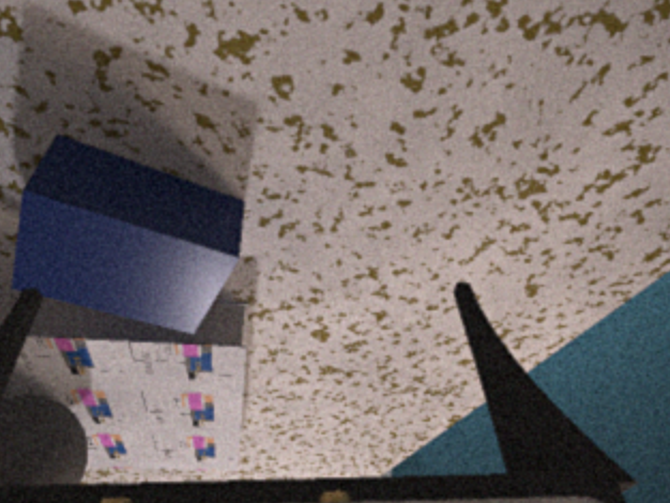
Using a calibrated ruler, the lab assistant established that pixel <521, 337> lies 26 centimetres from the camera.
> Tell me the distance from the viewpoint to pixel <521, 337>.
Measured from the camera, pixel <521, 337> is 26 centimetres away.
